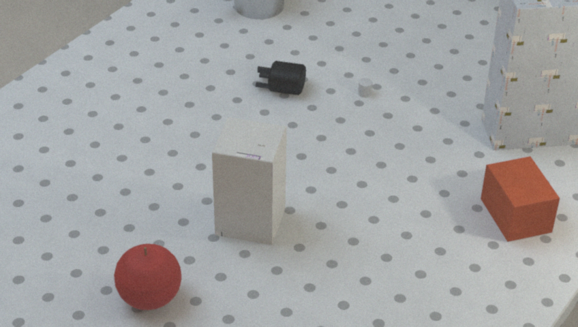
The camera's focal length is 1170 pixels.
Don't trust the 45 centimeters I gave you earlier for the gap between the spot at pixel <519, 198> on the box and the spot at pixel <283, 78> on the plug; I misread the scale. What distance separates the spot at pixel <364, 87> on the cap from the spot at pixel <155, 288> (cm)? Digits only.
46
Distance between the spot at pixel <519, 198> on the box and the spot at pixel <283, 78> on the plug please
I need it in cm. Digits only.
37
